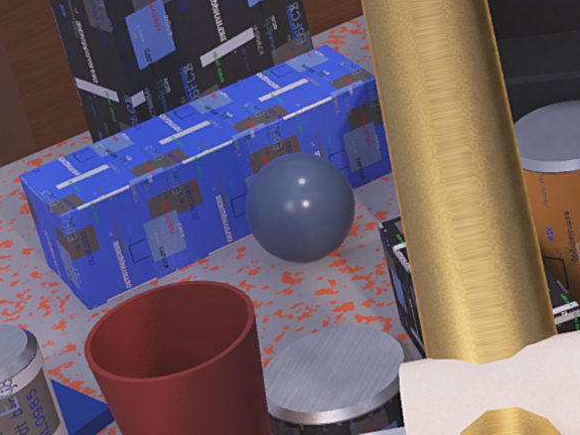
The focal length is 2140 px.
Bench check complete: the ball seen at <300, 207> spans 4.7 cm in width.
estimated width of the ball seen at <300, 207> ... 4.7 cm
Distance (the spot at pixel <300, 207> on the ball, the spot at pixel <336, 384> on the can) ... 12.1 cm
